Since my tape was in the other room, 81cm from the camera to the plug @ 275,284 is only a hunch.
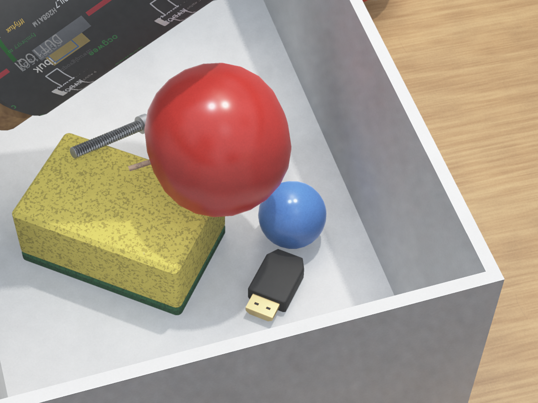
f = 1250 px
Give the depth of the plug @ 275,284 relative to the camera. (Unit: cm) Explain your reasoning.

True size ~ 2.1 cm
Edge pixels: (255, 275), (293, 295)
Apparent size = sqrt((293 - 255)**2 + (295 - 275)**2) = 43 px
Depth = focal length * true size / apparent size = 1250 * 2.1 / 43 = 61.0 cm
